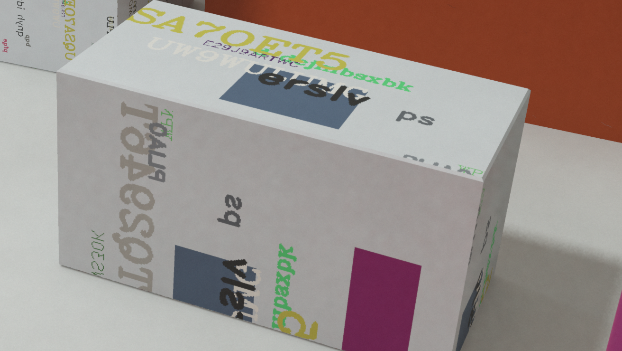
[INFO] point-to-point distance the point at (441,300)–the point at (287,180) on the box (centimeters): 5.8
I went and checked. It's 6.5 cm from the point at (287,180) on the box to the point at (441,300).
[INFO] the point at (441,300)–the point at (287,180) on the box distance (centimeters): 6.5
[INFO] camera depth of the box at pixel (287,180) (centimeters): 41.6
